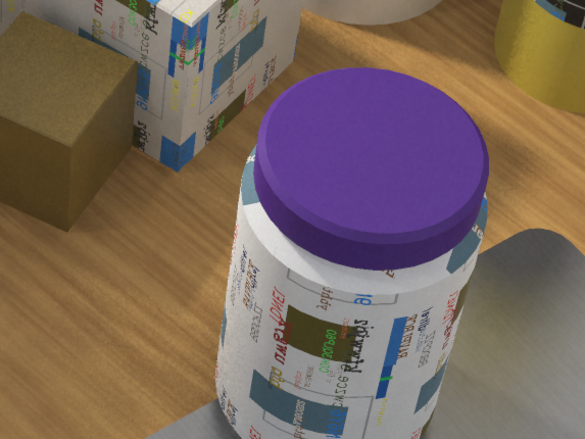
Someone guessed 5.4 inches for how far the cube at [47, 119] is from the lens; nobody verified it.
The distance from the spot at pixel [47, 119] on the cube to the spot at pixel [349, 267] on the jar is 5.5 inches.
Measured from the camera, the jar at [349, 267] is 22.2 inches away.
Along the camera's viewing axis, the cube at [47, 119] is 26 inches out.
